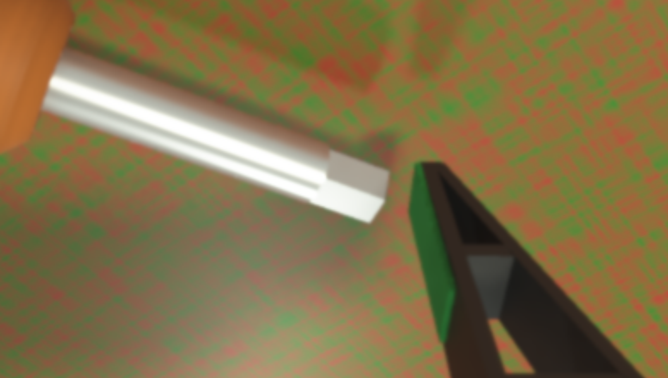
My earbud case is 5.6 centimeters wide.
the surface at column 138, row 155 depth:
13 centimeters.
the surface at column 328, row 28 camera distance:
11.8 centimeters.
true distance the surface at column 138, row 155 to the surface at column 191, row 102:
2.6 centimeters.
